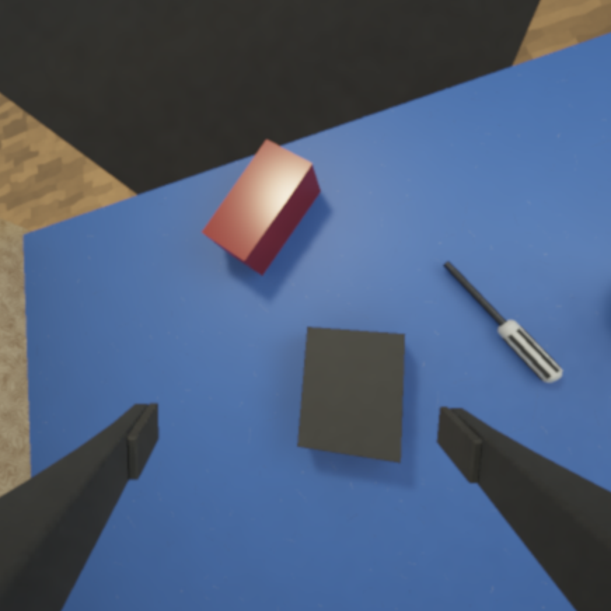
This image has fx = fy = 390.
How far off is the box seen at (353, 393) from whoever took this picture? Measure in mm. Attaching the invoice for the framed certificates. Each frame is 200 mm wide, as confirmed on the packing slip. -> approximately 368 mm
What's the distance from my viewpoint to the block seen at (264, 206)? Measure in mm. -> approximately 398 mm
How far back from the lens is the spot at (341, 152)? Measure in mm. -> approximately 463 mm
